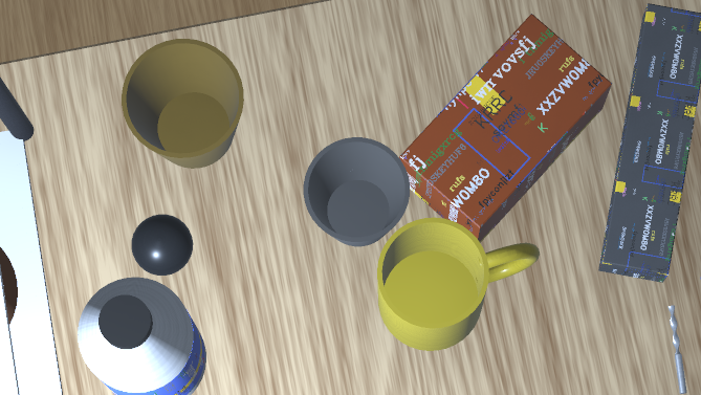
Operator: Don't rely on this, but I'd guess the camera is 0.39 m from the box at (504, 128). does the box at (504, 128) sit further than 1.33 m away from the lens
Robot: Yes.
